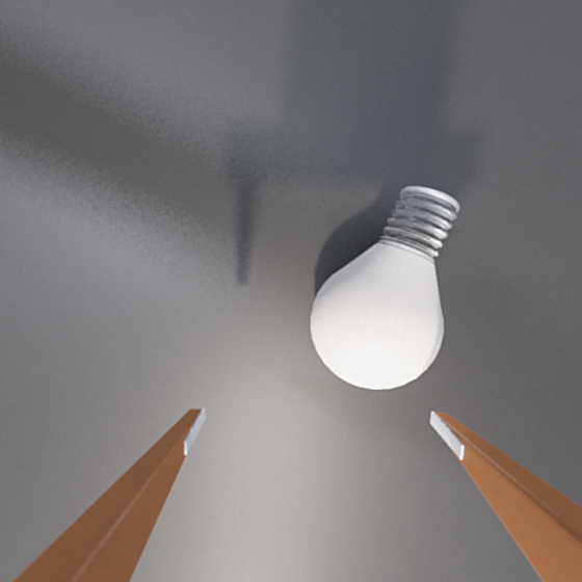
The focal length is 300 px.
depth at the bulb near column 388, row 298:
11 centimetres
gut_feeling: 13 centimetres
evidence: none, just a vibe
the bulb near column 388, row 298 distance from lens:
11 centimetres
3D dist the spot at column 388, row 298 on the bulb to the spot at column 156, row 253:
12 centimetres
